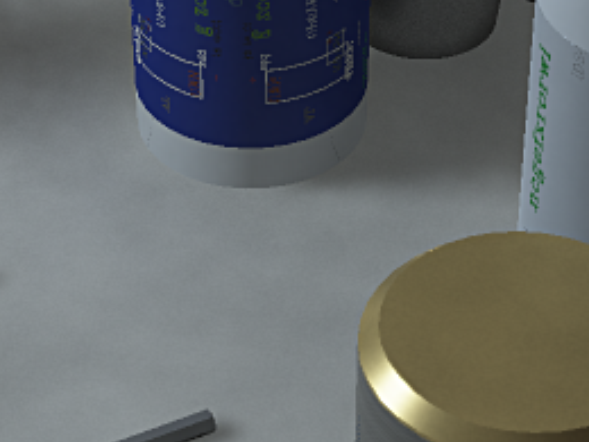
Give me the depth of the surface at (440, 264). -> roughly 18.9 inches
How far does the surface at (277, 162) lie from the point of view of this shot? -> roughly 27 inches
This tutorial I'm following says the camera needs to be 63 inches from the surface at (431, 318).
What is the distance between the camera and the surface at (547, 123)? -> roughly 22.5 inches
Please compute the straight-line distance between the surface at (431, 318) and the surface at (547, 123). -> roughly 4.6 inches
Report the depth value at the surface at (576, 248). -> roughly 19.1 inches
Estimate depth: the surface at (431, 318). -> roughly 18.4 inches
